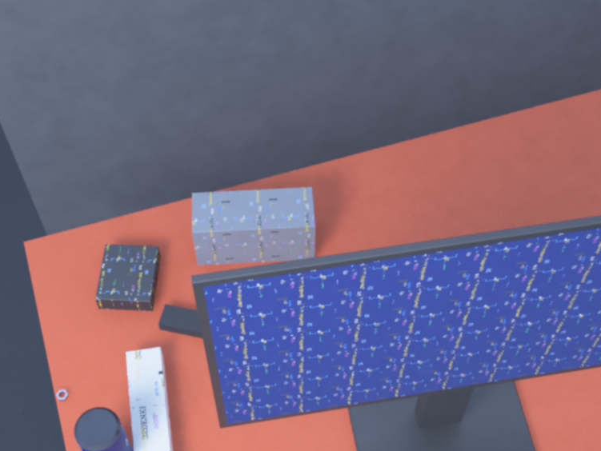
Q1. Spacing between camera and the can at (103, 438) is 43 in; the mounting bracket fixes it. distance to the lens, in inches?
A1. 43 in

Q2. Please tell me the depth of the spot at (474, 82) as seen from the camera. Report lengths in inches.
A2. about 77 in

